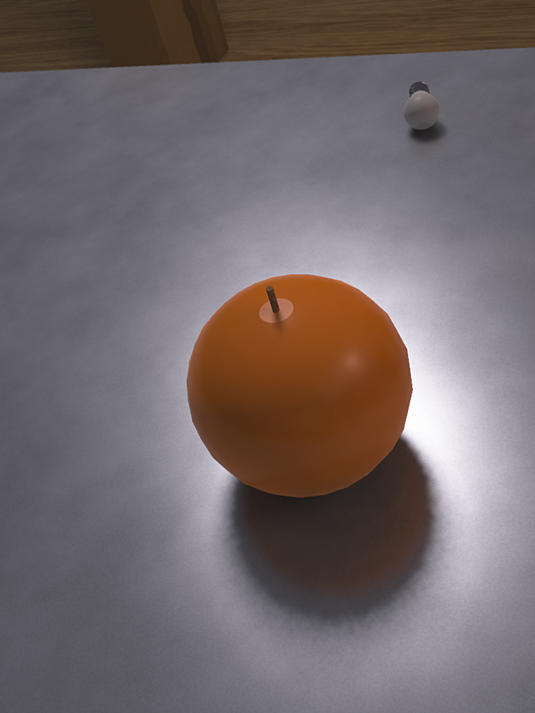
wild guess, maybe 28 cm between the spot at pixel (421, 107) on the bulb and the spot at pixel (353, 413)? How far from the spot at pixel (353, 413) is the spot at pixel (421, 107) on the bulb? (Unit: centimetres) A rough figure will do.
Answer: 26
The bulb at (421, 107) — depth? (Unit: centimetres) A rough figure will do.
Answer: 45
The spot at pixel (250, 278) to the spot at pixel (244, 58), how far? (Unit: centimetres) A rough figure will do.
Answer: 210
